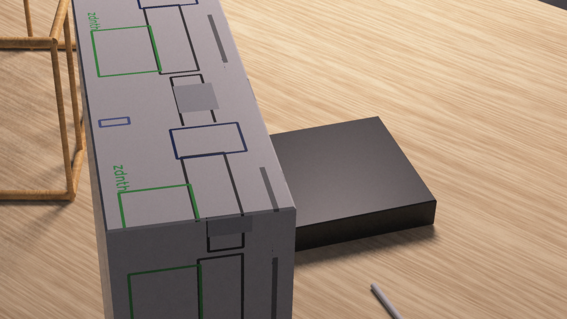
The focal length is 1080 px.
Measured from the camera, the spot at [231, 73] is 0.42 meters away.
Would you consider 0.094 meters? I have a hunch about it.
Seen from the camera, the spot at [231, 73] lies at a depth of 0.42 meters.
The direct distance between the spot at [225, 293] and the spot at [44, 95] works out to 0.469 meters.
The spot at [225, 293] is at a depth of 0.373 meters.
